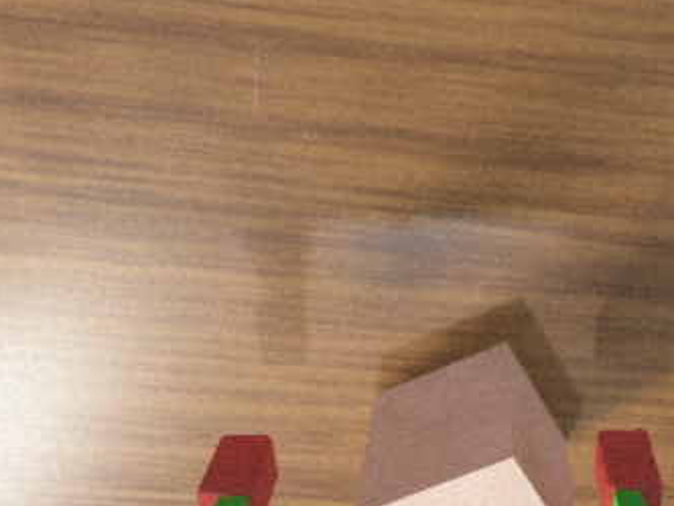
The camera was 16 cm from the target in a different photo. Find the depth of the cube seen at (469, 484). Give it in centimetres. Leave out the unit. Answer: 14
